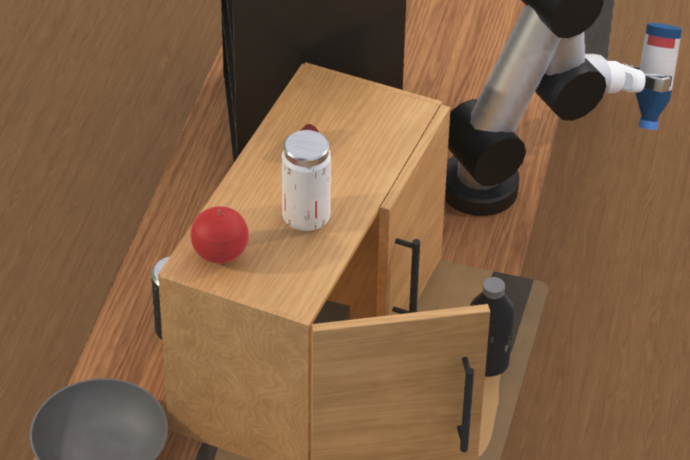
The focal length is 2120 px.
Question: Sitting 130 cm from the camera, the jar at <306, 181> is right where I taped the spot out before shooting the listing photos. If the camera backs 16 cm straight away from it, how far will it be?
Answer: 146 cm

